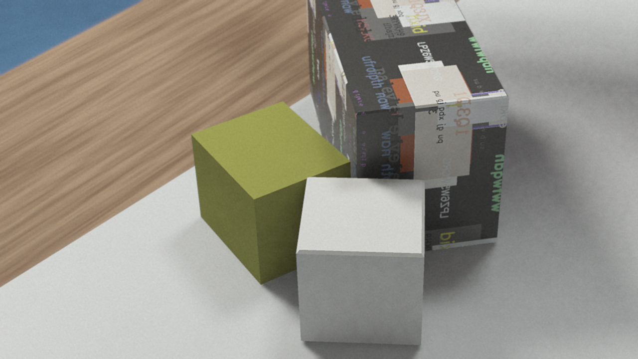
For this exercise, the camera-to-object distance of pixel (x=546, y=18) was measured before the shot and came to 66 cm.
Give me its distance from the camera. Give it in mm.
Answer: 660 mm.
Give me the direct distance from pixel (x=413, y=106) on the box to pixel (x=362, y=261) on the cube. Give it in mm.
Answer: Around 68 mm.
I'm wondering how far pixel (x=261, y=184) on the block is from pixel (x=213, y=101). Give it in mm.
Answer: Around 151 mm.
